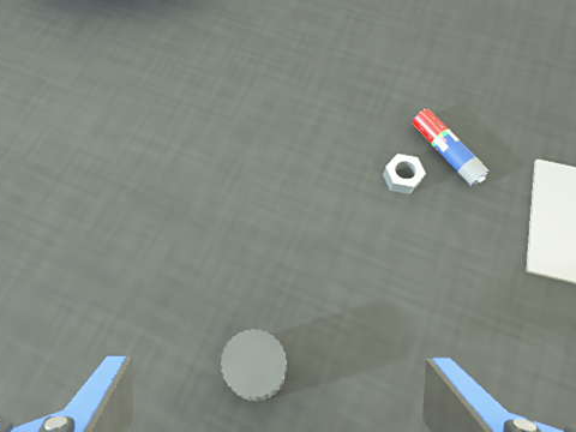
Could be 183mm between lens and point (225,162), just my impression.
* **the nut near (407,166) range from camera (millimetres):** 245
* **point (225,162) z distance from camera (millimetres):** 249
